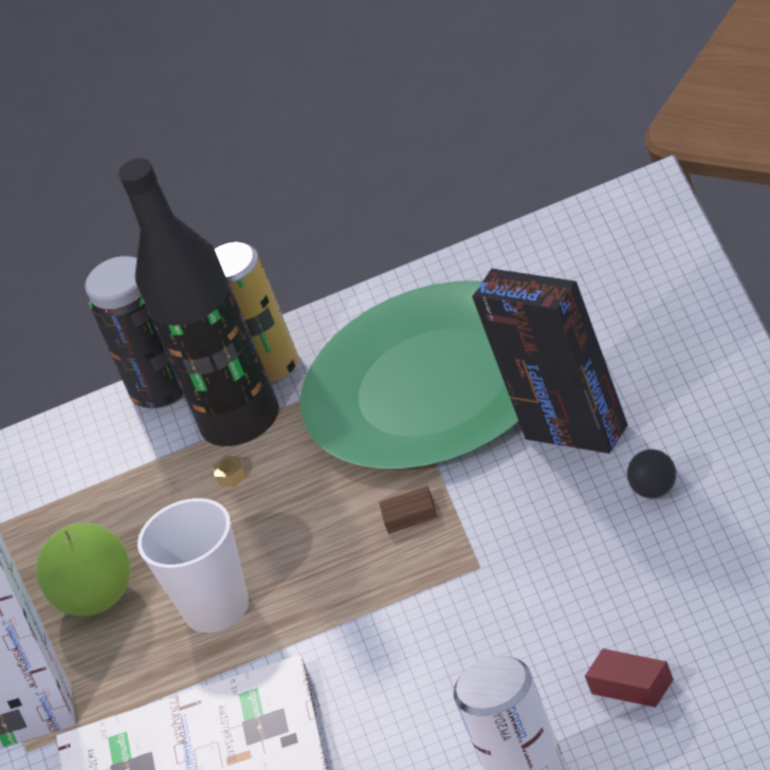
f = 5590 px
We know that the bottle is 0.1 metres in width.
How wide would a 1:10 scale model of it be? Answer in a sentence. Going by the figure you gave, it's 0.01 metres.
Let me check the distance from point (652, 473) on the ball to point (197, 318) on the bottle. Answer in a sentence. Measured in 3D, the distance from point (652, 473) on the ball to point (197, 318) on the bottle is 0.58 metres.
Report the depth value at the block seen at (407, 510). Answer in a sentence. Measured from the camera, the block seen at (407, 510) is 6.44 metres away.
